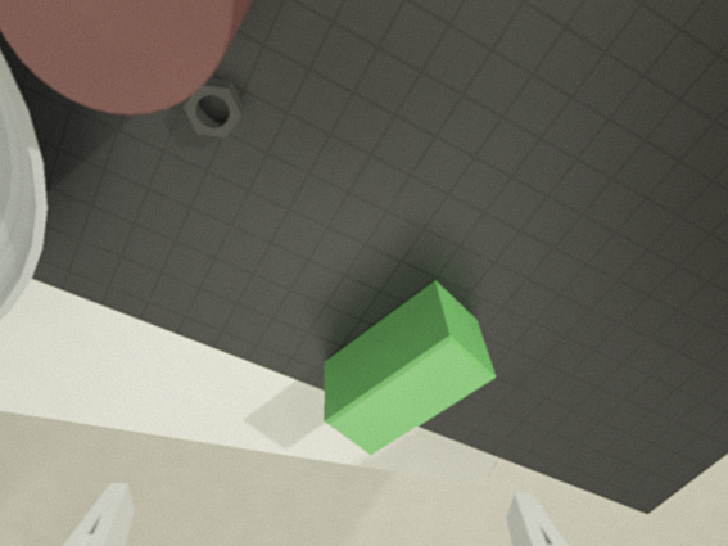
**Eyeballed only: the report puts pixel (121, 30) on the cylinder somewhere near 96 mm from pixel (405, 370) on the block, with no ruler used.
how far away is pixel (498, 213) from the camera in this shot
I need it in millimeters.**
229 mm

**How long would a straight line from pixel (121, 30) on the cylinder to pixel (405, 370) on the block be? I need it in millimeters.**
142 mm

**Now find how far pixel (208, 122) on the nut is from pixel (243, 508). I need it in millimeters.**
1373 mm

